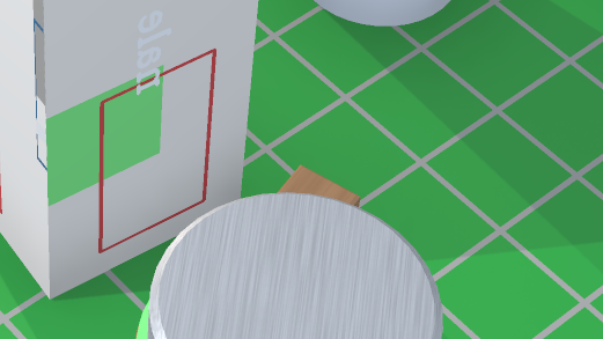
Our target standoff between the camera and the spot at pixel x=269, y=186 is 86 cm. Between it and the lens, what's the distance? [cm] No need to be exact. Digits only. 64
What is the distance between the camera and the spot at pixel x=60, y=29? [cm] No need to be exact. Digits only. 52
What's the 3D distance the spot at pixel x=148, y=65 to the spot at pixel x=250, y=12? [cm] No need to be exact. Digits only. 3
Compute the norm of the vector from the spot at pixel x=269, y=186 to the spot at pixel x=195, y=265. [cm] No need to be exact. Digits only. 19
